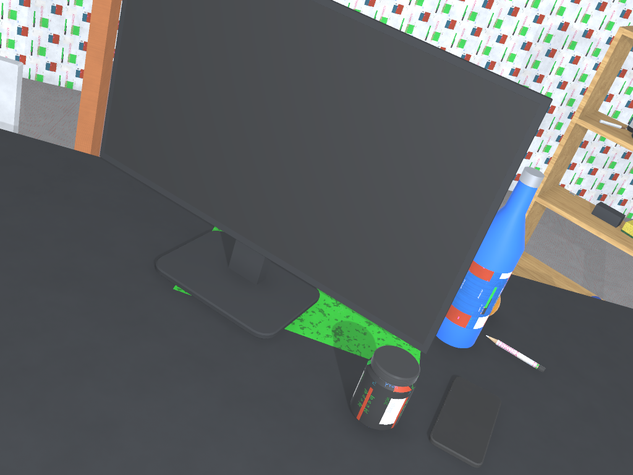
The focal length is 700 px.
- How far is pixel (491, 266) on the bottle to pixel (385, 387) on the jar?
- My estimate is 277 millimetres.
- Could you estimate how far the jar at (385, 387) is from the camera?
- Around 861 millimetres.
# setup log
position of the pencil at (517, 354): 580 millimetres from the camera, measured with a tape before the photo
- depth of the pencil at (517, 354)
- Depth: 580 millimetres.
